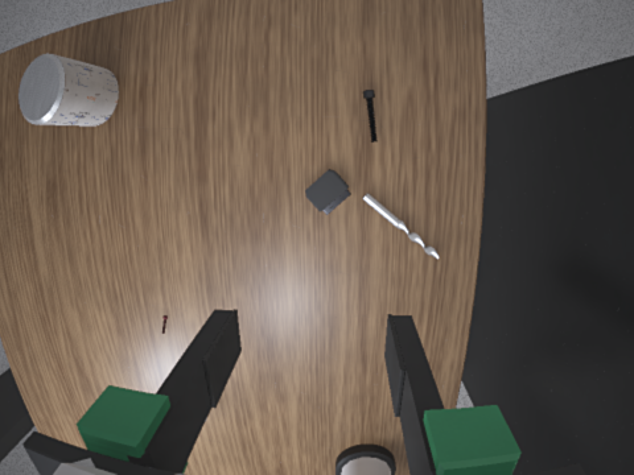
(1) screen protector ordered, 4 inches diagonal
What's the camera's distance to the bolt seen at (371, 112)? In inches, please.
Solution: 14.5
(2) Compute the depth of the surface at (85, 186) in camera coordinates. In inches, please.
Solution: 16.5
